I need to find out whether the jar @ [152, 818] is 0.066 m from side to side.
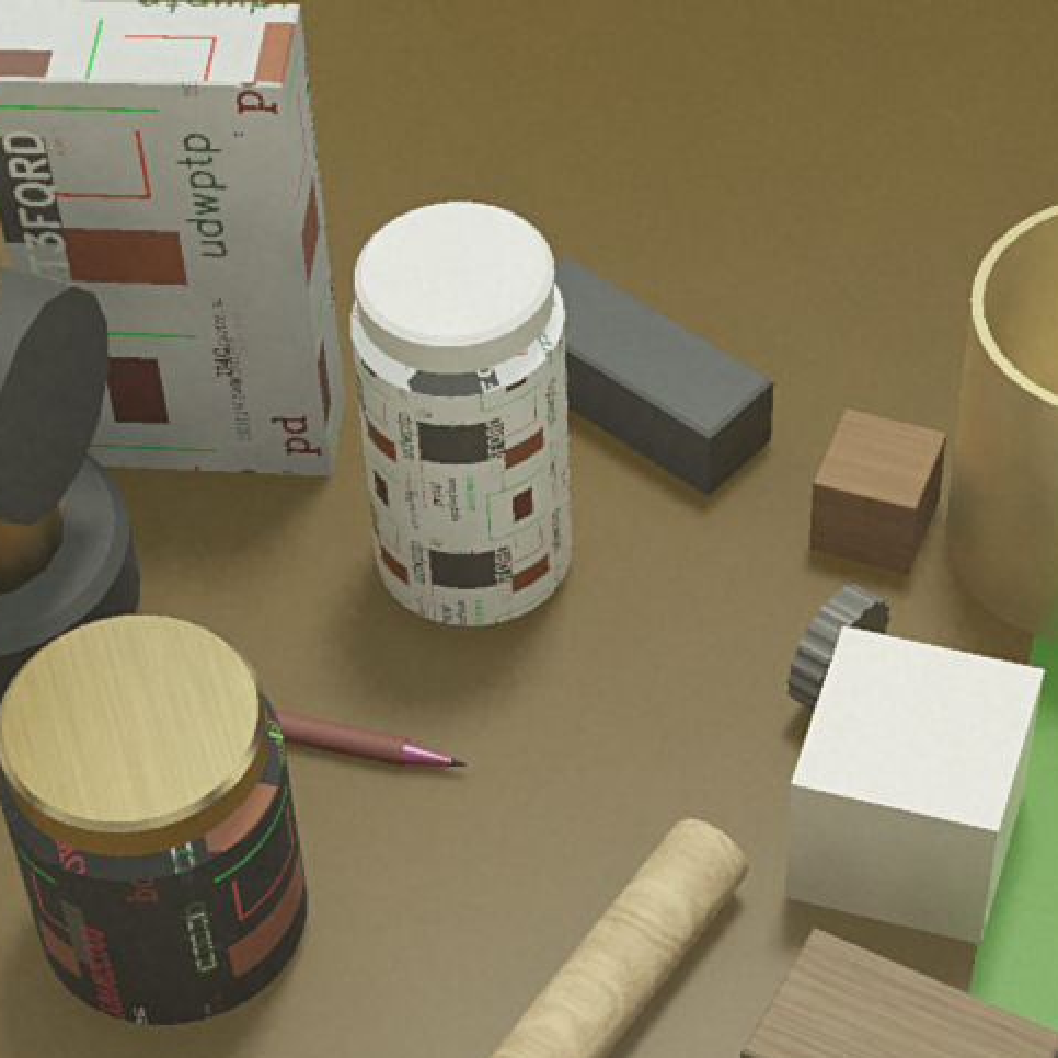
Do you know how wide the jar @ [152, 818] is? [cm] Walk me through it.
Distance ≈ 85.6 cm
Edges: (12, 842), (289, 796)
Span in pixels = √((289 - 12)² + (842 - 796)²) = 281 px
Focal length ≈ 3170 px
Actual span = distance × span in pixels / focal length = 85.6 × 281 / 3170 = 7.6 cm
